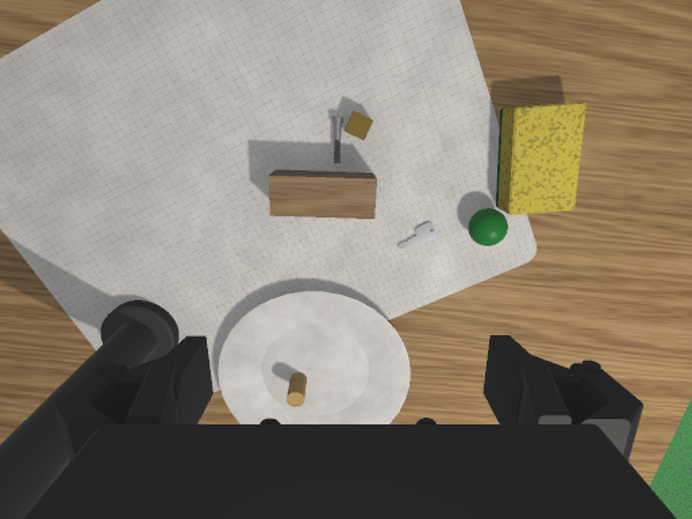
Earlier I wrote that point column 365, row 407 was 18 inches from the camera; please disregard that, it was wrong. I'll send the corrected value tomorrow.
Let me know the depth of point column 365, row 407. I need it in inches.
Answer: 21.6
